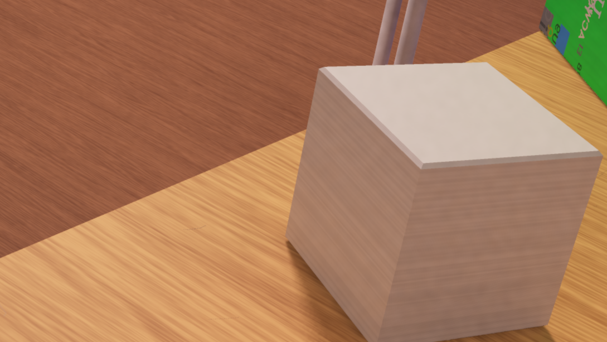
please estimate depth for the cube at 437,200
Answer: 11.1 inches
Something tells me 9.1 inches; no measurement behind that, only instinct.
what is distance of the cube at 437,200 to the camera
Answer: 11.1 inches
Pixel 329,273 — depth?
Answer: 12.5 inches
